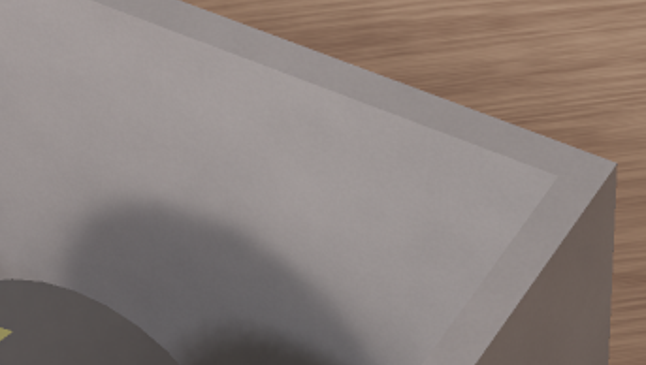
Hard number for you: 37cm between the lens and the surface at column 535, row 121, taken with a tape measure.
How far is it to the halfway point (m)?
0.185
